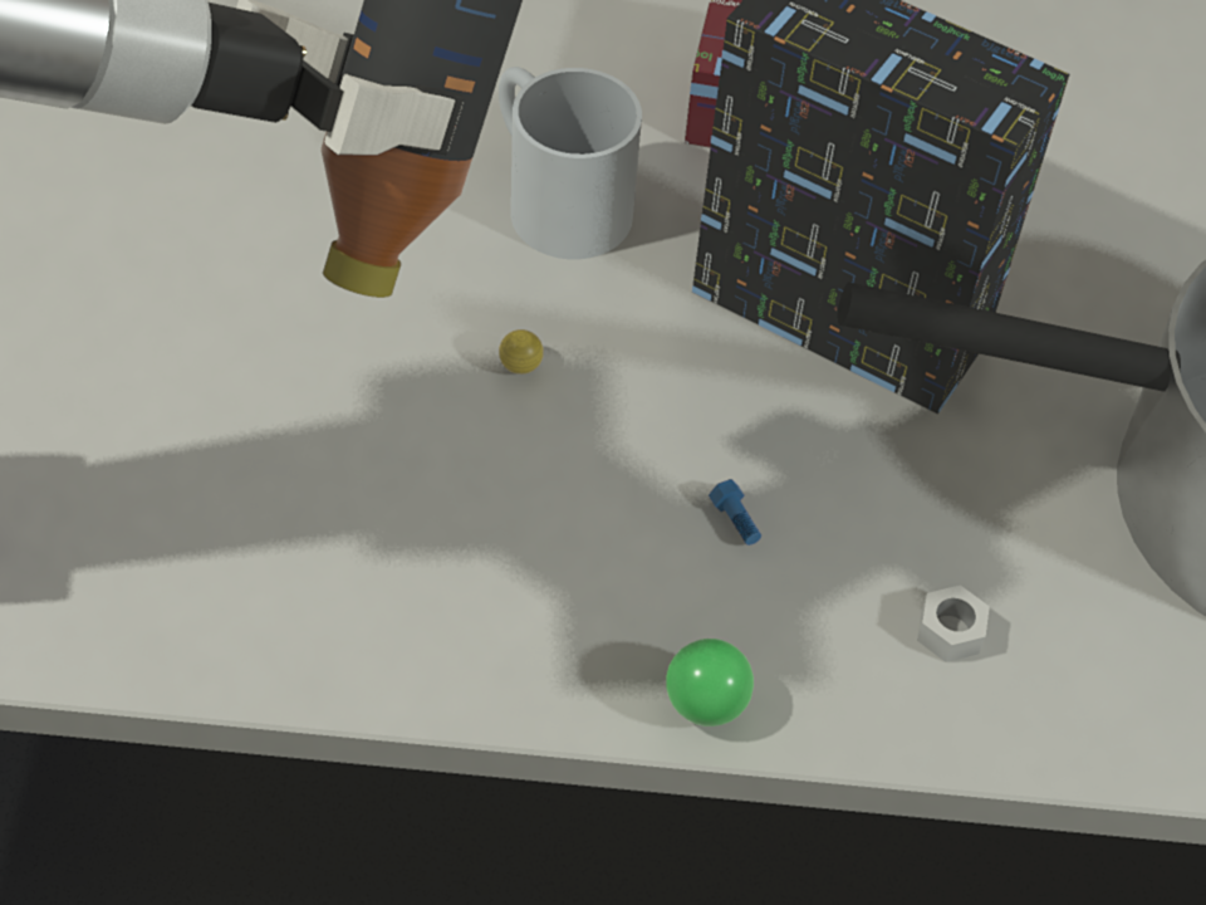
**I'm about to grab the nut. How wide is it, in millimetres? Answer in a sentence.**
For the nut, the width is 33 mm.

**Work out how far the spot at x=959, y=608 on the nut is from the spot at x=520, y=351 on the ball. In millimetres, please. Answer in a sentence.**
The vector from the spot at x=959, y=608 on the nut to the spot at x=520, y=351 on the ball has a length of 274 mm.

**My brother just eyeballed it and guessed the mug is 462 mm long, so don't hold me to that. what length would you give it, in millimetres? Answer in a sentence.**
The overall length of the mug works out to 108 mm.

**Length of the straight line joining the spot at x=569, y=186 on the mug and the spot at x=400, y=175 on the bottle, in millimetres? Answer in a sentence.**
A string stretched from the spot at x=569, y=186 on the mug to the spot at x=400, y=175 on the bottle would measure 353 mm.

